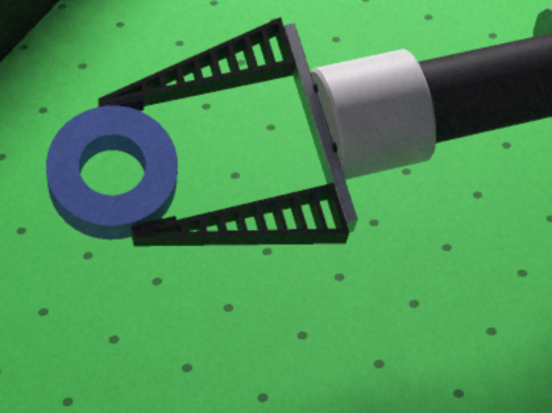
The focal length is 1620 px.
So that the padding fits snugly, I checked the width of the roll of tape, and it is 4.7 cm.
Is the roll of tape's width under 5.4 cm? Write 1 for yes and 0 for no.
1

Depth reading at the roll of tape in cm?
59.5

